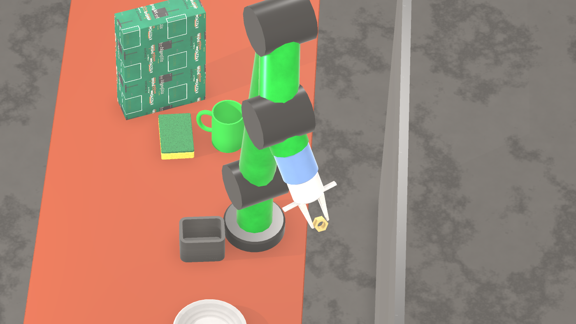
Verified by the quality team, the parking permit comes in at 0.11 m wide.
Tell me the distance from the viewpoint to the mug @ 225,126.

5.29 m.

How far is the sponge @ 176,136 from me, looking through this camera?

5.35 m.

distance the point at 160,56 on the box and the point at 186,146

0.21 m.

